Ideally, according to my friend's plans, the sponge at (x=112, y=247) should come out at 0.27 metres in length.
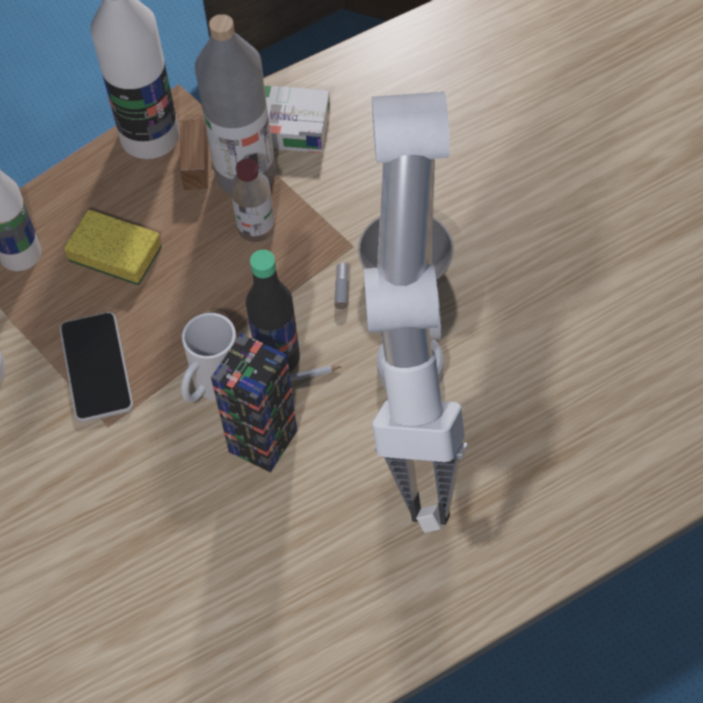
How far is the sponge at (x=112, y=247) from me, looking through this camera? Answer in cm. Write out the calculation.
Physical size ≈ 12.0 cm
Edge pixels: (73, 233), (153, 261)
Size in the image = sqrt((153 - 73)^2 + (261 - 233)^2) = 85 px
Focal length ≈ 1520 px
Depth = focal length * physical size / size in the image = 1520 * 12.0 / 85 = 214.6 cm
